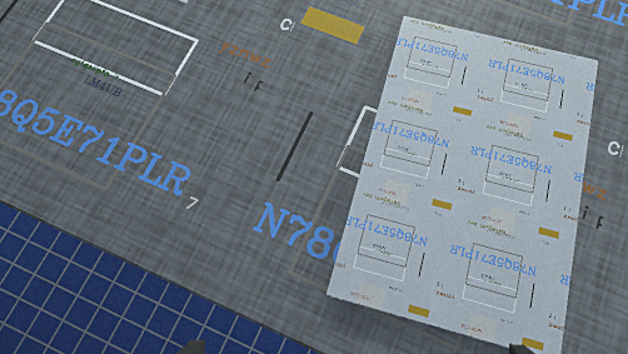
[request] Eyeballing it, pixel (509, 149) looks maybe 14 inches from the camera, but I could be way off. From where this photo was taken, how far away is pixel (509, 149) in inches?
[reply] 13.7 inches
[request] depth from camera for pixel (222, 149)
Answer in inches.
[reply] 14.7 inches
